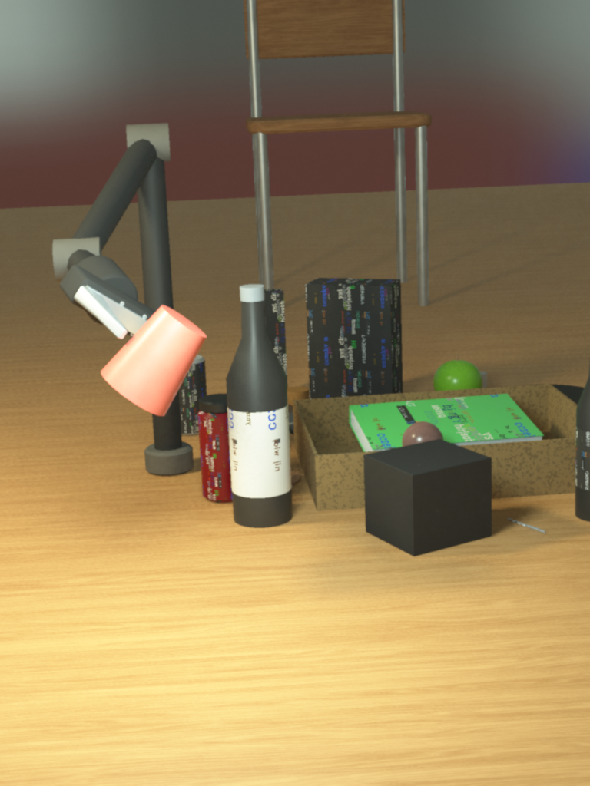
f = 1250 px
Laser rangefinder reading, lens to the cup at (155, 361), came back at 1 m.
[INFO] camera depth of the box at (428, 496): 1.1 m
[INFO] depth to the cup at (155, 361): 1 m
